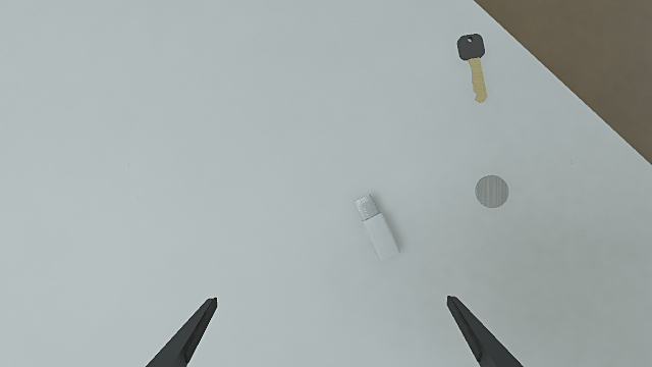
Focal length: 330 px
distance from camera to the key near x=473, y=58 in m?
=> 0.247
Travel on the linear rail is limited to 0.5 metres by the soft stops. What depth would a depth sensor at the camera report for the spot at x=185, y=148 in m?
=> 0.241
